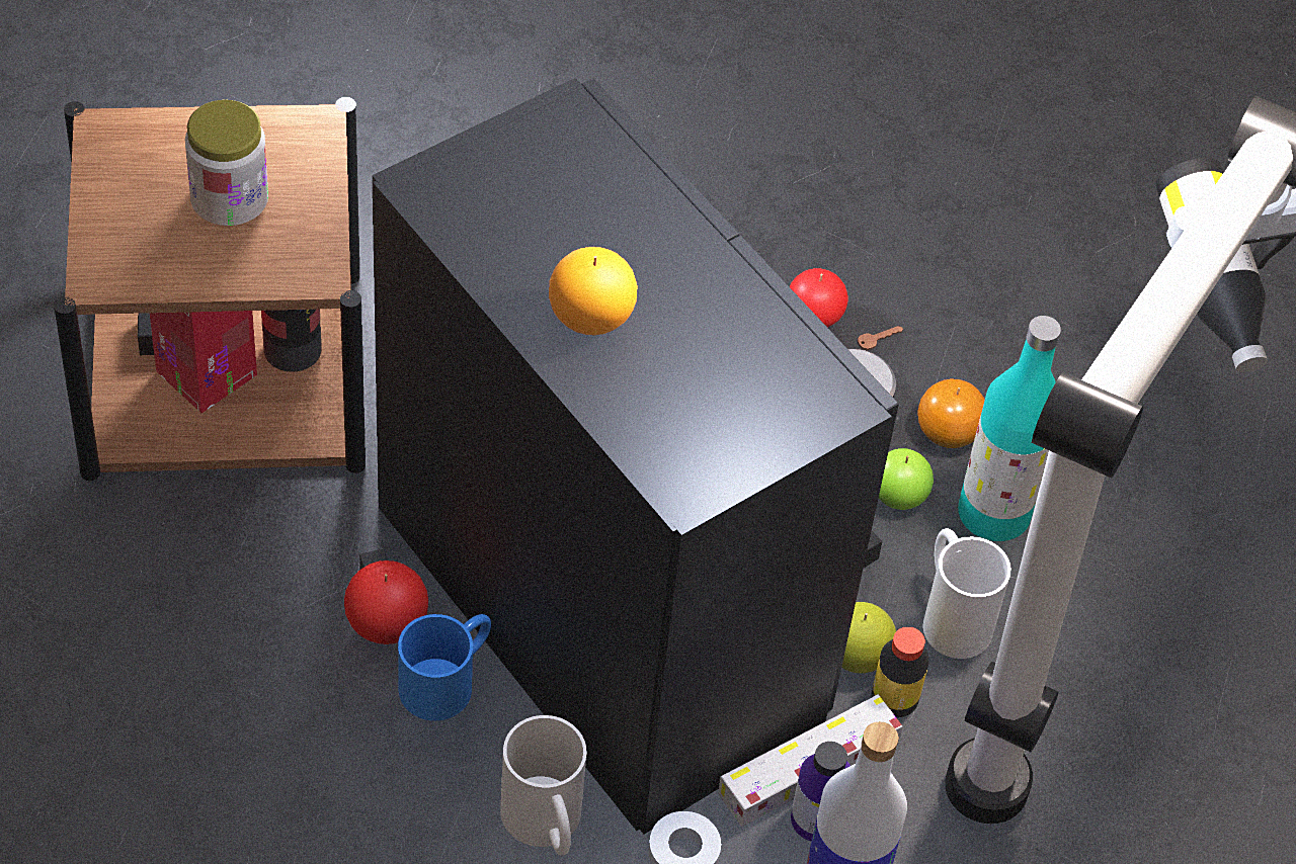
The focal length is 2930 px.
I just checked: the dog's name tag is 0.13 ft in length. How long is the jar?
Approx. 0.4 ft

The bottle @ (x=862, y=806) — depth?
Approx. 8.3 ft

